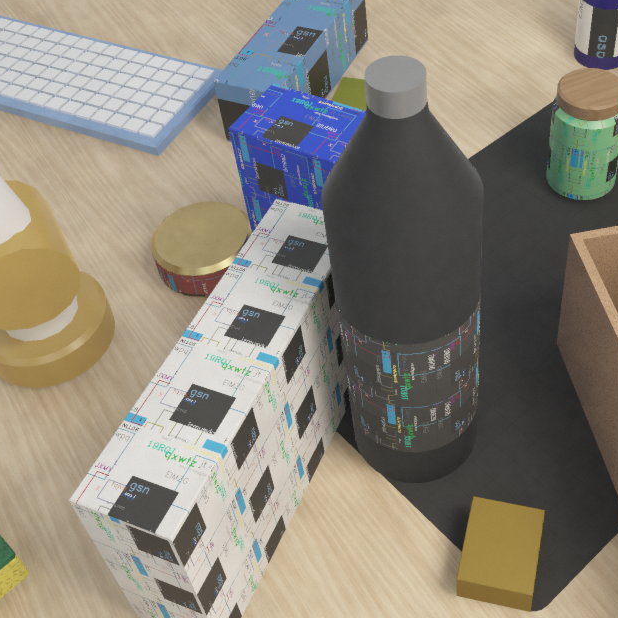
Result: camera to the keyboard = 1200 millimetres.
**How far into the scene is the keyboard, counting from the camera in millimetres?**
1200

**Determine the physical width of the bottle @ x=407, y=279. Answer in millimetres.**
102

